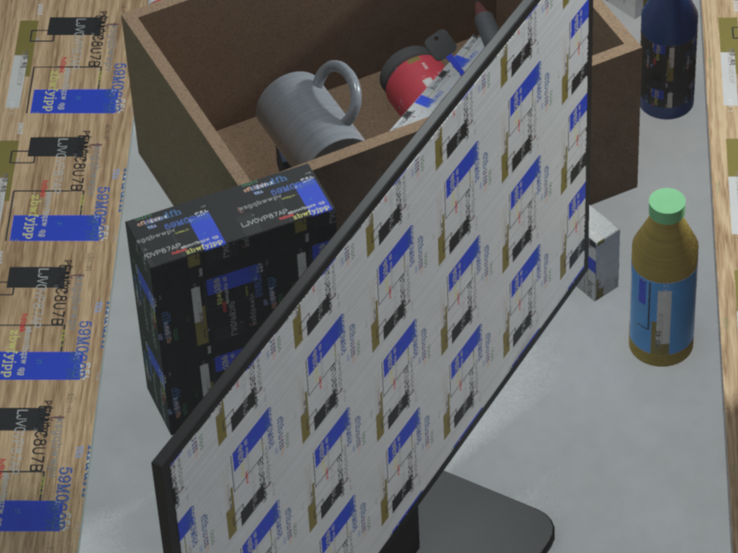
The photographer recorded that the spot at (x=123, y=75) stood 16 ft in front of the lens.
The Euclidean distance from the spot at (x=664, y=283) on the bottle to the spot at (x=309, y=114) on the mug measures 1.5 ft.
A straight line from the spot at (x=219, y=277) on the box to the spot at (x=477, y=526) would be 1.2 ft long.
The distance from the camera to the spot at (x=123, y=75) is 16 ft.
